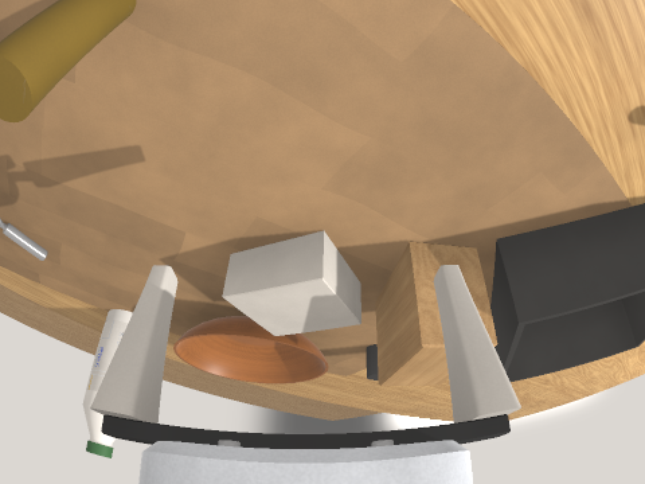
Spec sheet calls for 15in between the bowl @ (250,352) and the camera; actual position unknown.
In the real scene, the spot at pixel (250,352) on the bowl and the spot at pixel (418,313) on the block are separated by 10.8in, point to point.
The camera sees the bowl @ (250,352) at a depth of 17.3in.
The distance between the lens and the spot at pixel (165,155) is 7.8in.
